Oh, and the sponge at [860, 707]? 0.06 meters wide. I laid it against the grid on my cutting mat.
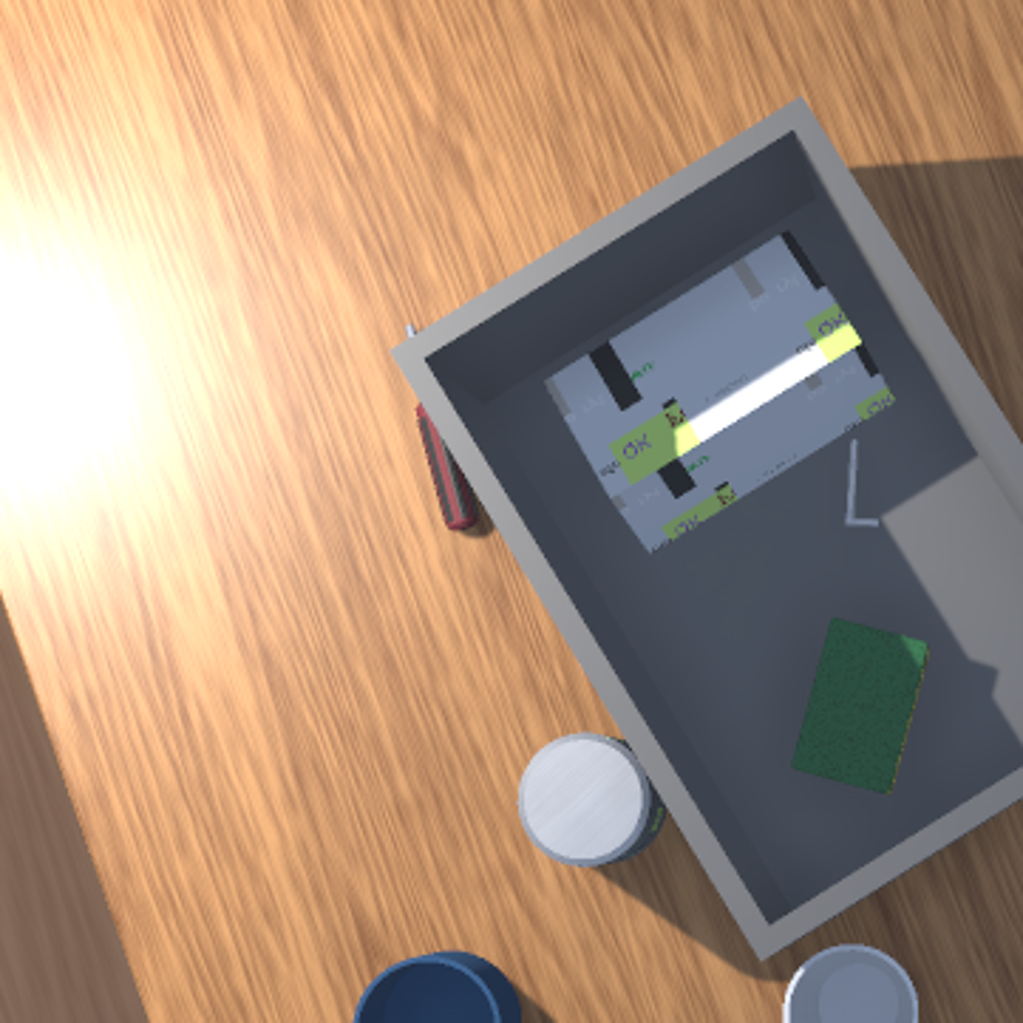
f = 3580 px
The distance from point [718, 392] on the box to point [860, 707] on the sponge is 0.2 meters.
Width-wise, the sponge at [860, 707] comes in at 0.06 meters.
